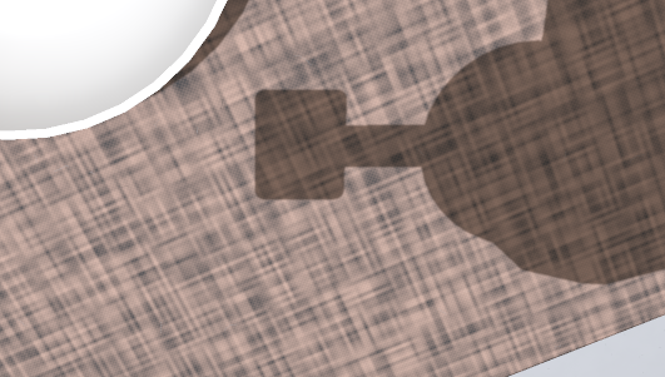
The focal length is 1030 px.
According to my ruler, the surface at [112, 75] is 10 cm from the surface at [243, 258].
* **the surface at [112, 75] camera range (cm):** 37
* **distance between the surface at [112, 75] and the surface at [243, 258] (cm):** 10
